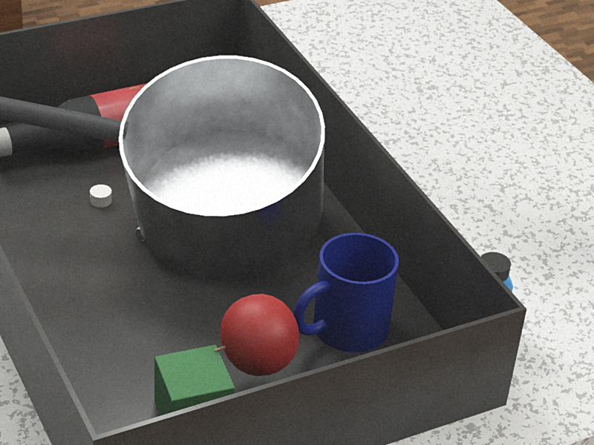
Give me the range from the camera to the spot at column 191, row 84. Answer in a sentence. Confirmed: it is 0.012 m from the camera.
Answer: About 1.48 m, going by the photo. Is 0.012 m a typo?
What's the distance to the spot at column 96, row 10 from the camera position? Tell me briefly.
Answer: 3.4 m or so.
